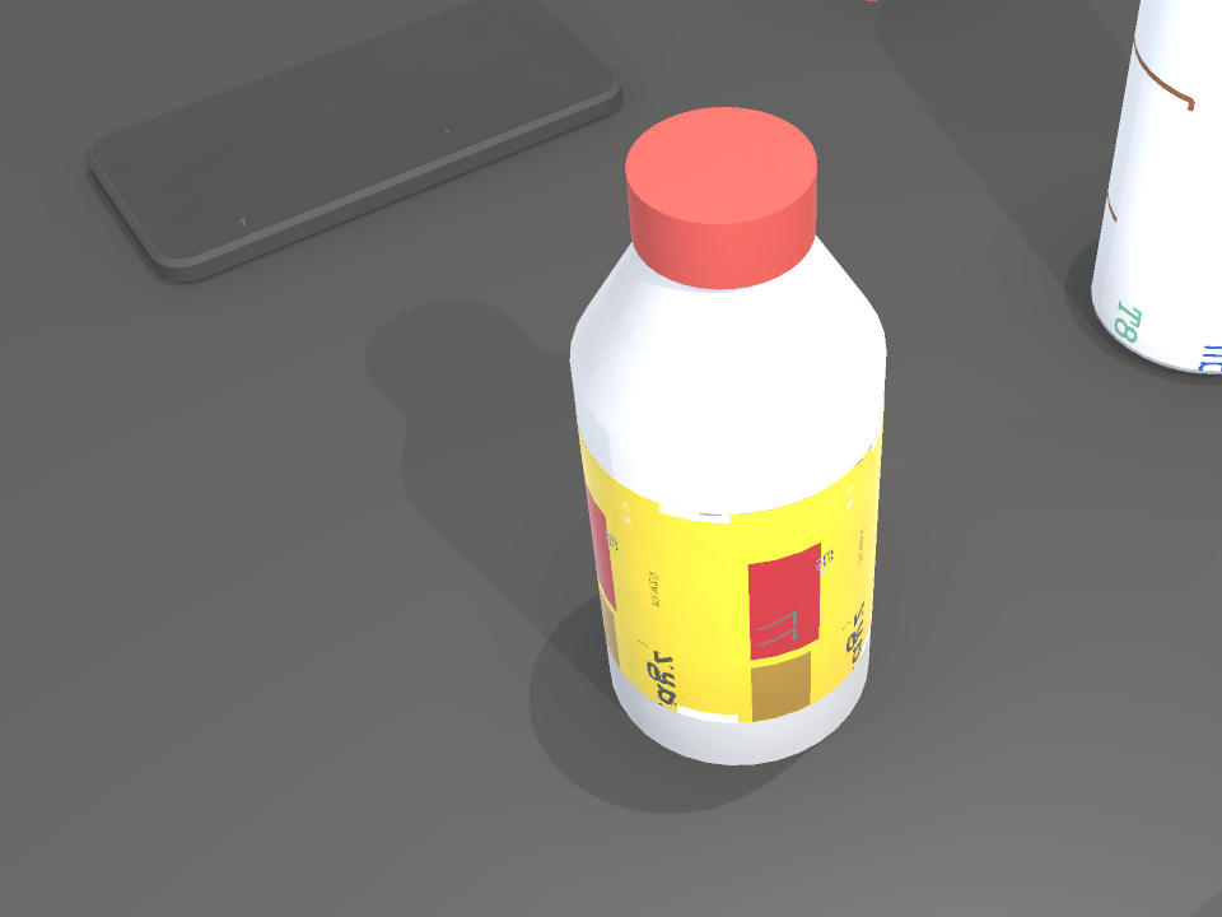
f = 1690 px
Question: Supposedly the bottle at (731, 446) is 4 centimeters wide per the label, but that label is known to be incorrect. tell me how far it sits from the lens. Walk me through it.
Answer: True span: about 5.2 cm
Opposite edges: (579, 436), (881, 436)
Apparent span = 881 - 579 = 302 px
Distance = focal length * true span / apparent span = 1690 * 5.2 / 302 = 29.1 cm
